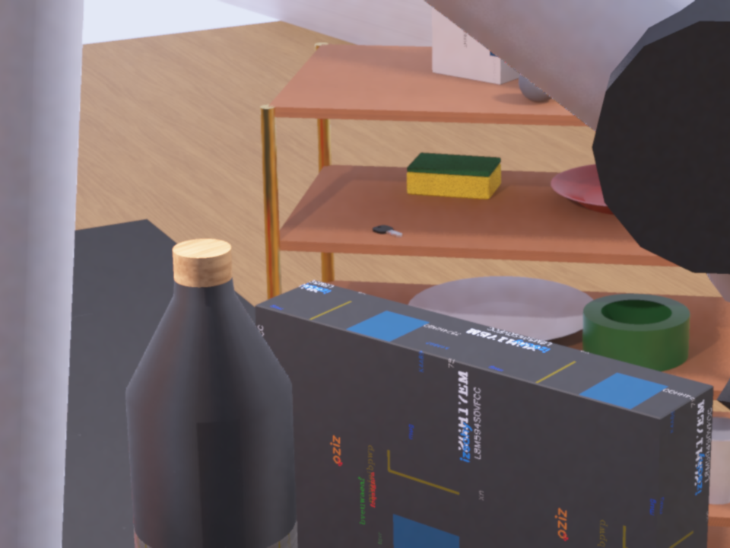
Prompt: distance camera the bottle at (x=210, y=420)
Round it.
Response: 103cm

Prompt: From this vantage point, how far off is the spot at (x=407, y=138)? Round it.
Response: 462cm

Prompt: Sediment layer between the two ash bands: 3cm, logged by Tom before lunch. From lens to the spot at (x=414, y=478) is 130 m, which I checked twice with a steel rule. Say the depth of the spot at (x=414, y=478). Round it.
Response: 130 m can't be right. It looks like about 126cm.

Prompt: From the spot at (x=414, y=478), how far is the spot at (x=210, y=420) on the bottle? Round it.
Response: 26cm

